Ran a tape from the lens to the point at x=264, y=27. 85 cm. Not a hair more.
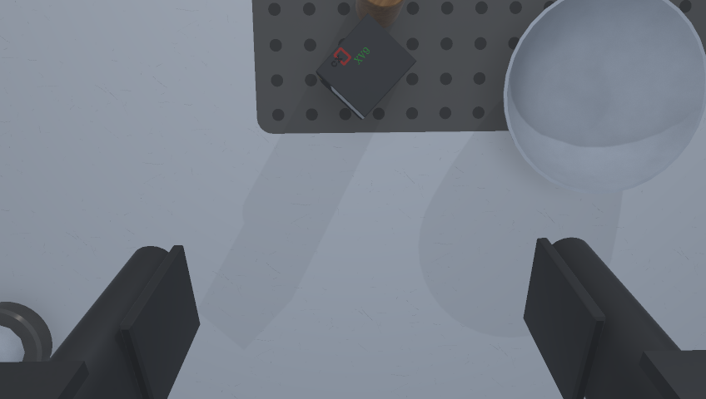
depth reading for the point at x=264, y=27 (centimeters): 85
